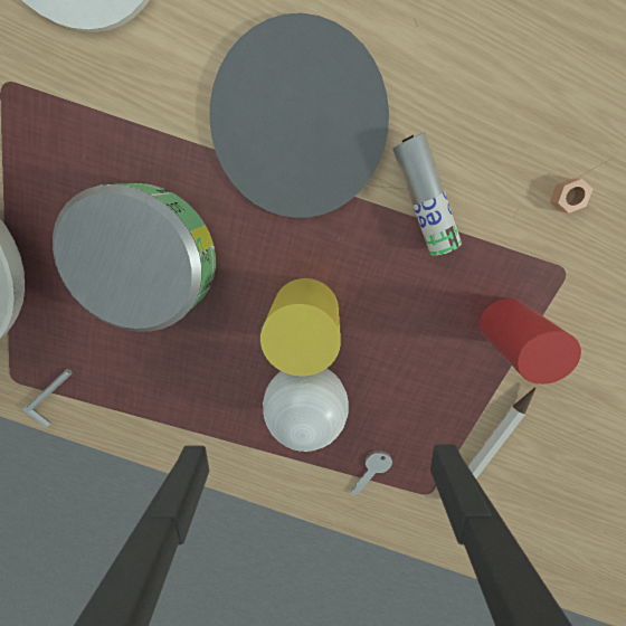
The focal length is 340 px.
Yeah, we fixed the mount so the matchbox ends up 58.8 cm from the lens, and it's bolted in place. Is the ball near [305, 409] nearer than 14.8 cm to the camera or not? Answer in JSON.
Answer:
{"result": false}
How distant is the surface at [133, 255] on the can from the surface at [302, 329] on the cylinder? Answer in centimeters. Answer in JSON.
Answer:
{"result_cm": 10.2}
